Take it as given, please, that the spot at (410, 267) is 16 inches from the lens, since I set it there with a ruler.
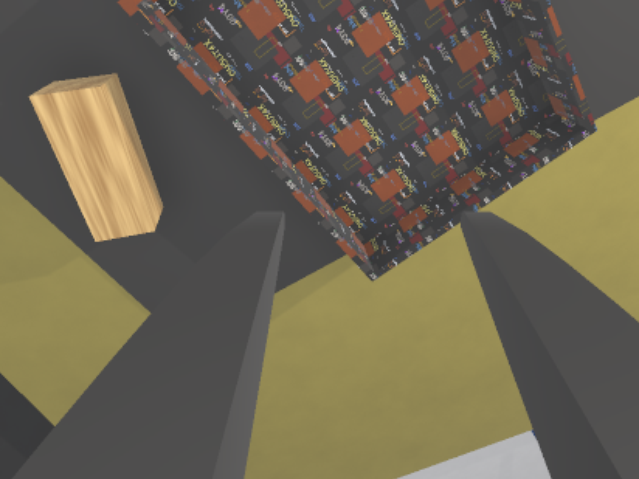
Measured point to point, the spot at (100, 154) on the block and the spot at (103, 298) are 6 inches apart.
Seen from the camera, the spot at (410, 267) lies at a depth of 16 inches.
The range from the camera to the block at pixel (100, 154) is 10.7 inches.
